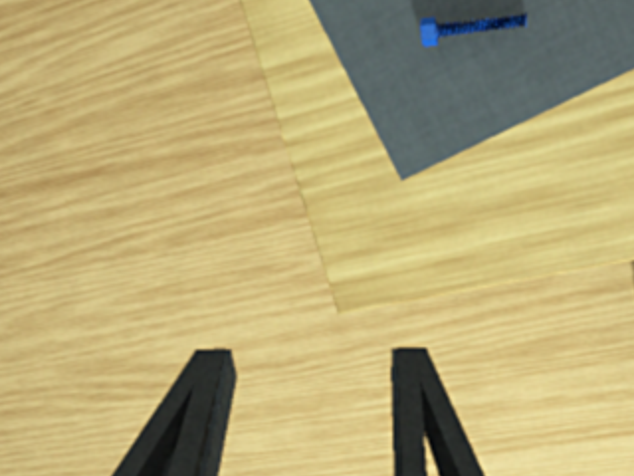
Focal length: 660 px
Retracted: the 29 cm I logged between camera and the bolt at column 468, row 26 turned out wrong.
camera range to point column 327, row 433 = 121 cm
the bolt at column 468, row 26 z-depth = 35 cm
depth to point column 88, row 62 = 110 cm
